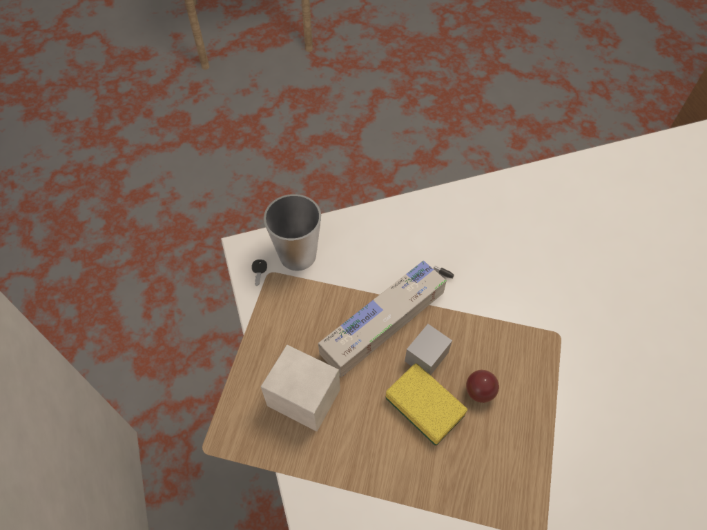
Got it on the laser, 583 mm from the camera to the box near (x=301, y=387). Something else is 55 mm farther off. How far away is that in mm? Going by the figure you gave, it's 638 mm.
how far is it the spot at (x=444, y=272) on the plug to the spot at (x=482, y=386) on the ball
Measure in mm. I get 150 mm.
